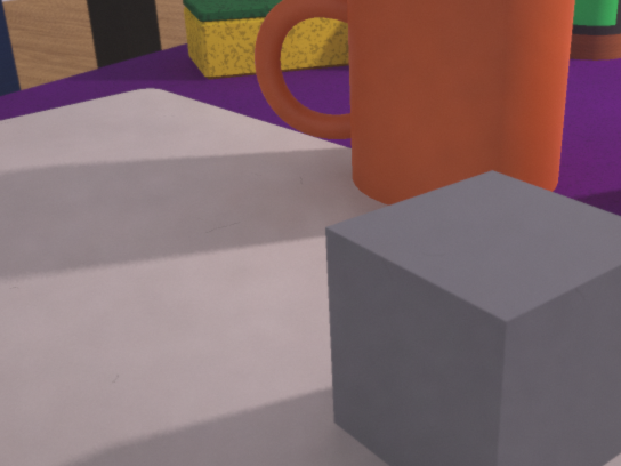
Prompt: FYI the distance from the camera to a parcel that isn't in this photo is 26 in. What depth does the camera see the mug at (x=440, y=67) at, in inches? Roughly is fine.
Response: approx. 11 in

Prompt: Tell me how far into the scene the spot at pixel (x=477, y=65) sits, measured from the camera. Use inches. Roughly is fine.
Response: approx. 11 in

